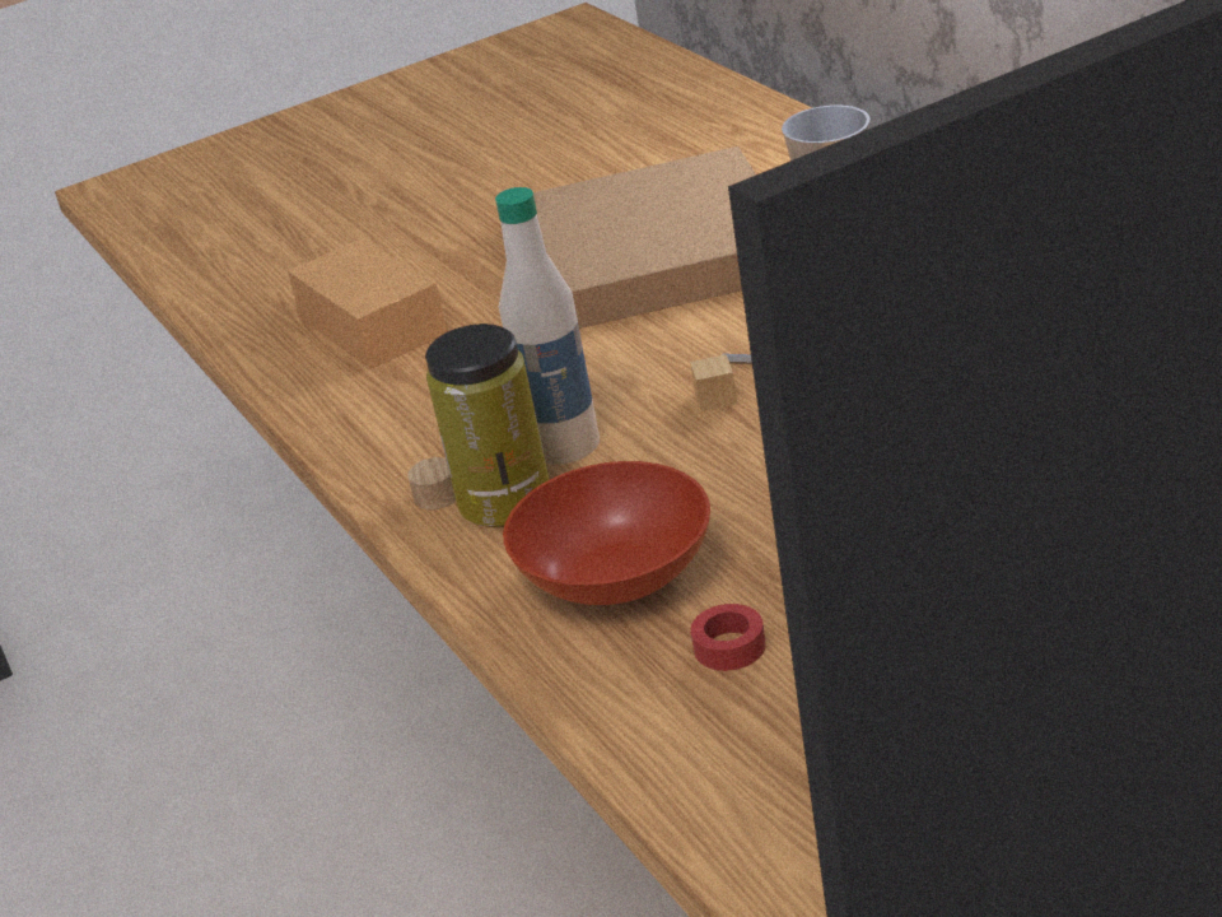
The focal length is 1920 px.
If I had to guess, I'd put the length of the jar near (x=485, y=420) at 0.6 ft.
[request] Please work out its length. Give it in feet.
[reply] 0.5 ft.
